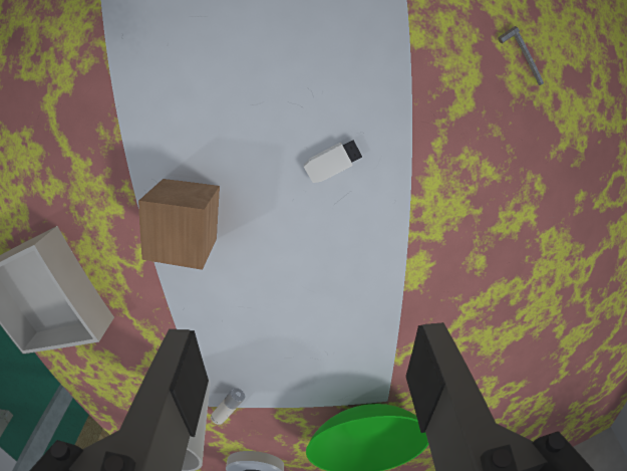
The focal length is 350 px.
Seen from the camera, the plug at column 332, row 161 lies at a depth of 24.6 cm.
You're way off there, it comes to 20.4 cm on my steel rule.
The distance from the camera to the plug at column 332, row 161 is 20.4 cm.
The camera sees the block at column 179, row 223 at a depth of 18.4 cm.
